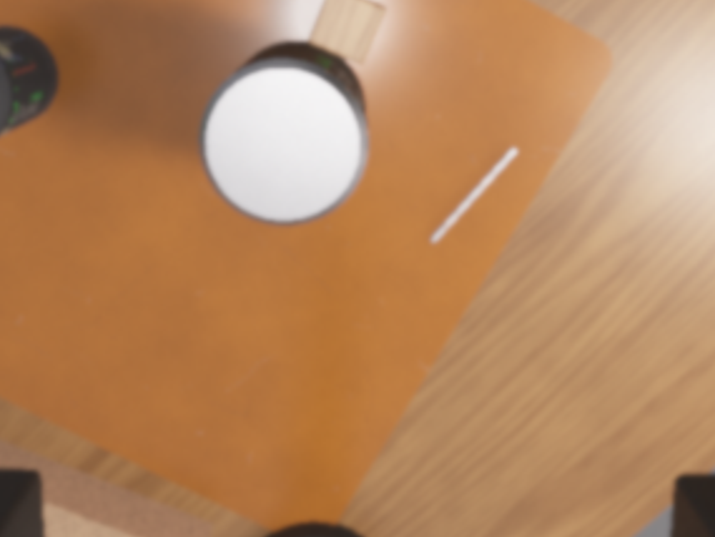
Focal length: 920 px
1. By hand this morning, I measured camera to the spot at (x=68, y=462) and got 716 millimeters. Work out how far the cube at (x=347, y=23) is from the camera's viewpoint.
569 millimeters
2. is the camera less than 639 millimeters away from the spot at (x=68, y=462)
no
